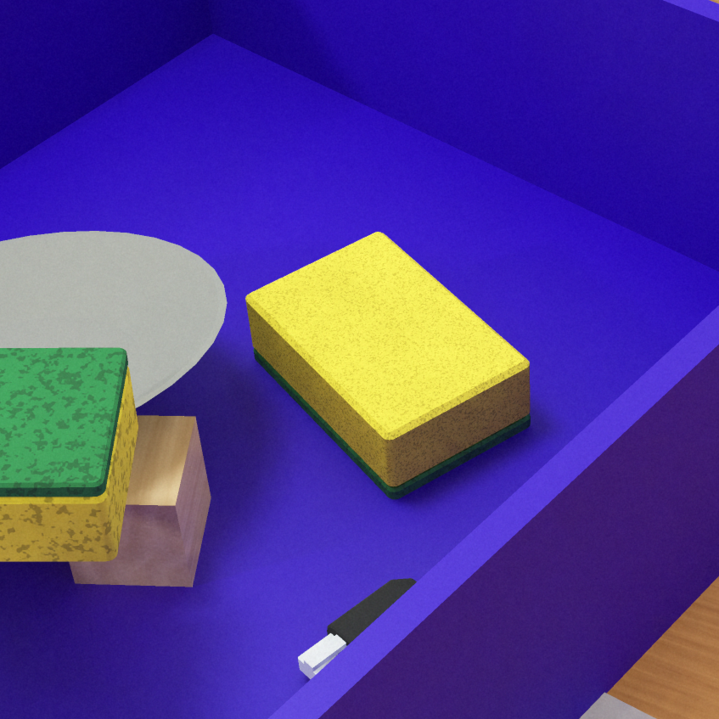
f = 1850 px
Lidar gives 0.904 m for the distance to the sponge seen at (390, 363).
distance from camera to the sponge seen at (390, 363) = 0.904 m
